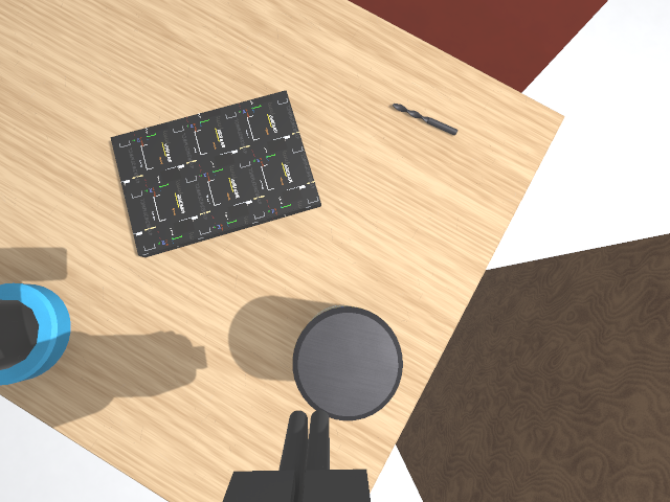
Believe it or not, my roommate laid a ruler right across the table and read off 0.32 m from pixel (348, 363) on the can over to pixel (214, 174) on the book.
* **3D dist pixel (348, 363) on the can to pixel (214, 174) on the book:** 0.32 m
